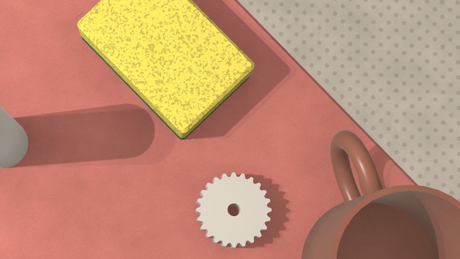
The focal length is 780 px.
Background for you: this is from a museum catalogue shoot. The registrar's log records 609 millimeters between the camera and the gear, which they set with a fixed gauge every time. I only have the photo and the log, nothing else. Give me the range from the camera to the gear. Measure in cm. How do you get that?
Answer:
Distance ~ 60.9 cm (as stated)
So the depth is 60.9 cm.
